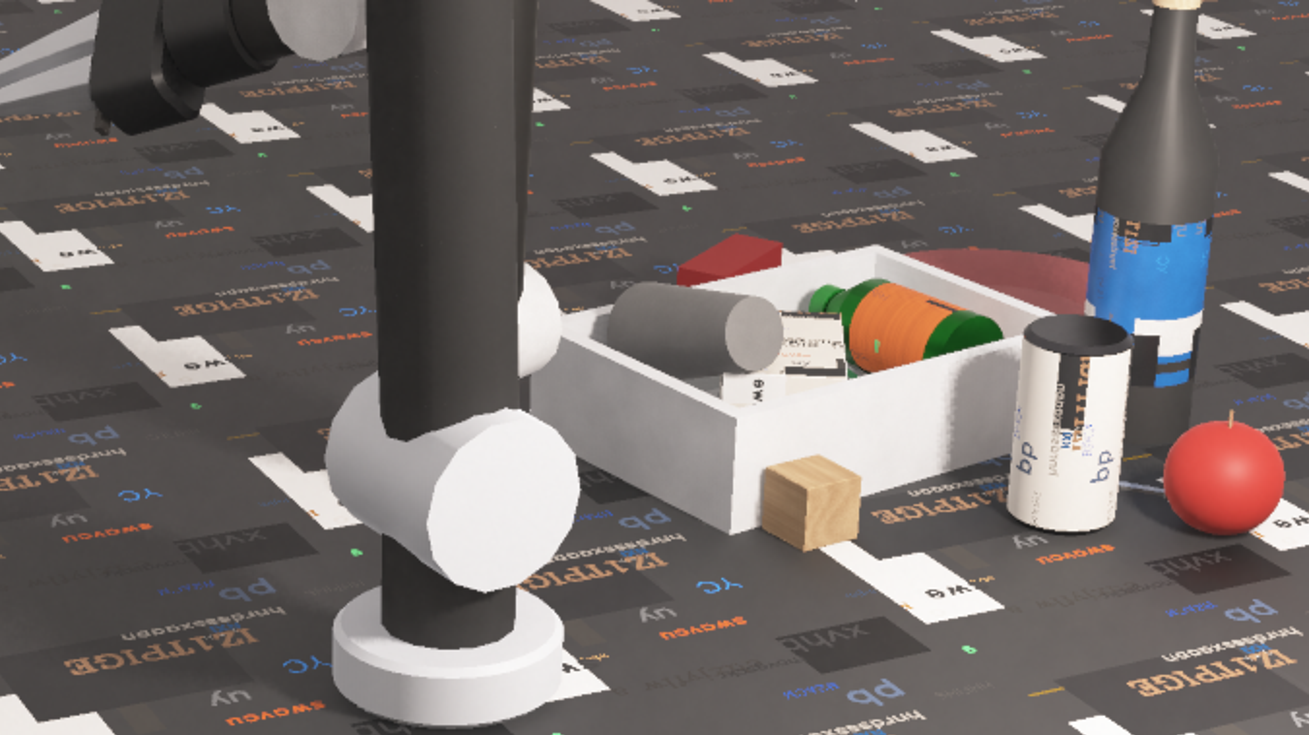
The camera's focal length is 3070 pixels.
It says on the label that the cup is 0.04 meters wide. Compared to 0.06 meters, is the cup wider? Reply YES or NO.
NO

